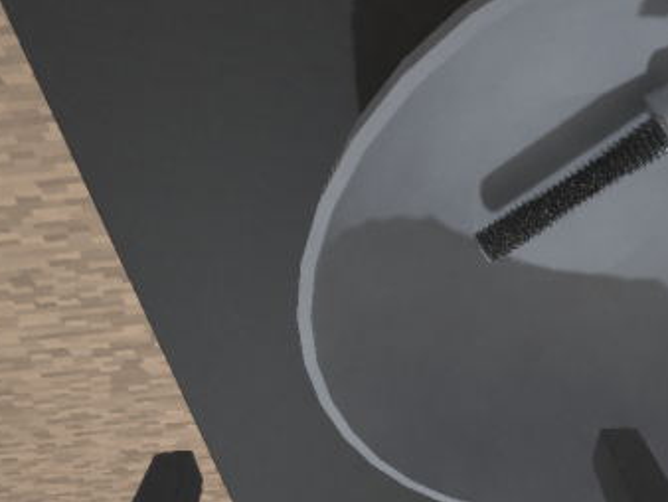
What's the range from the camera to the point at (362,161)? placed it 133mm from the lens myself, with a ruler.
133mm
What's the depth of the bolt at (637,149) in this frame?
145mm
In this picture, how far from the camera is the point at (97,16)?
156mm
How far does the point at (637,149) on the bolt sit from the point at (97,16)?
136mm
